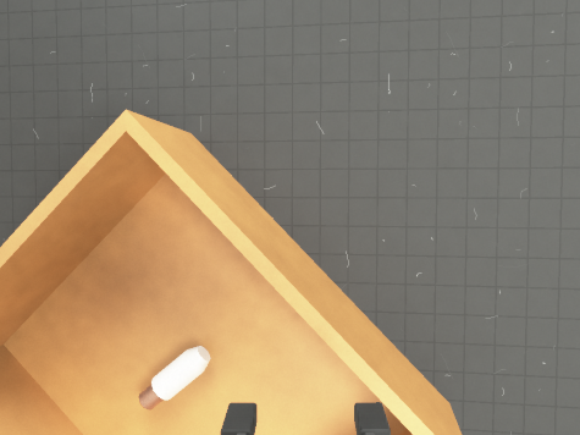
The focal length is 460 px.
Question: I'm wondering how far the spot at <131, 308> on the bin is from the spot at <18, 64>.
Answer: around 0.162 metres

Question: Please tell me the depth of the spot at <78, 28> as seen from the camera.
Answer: around 0.277 metres

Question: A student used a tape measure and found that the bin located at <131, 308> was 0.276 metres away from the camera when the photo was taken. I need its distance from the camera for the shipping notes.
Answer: 0.276 metres

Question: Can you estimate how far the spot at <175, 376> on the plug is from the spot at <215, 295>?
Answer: around 0.049 metres

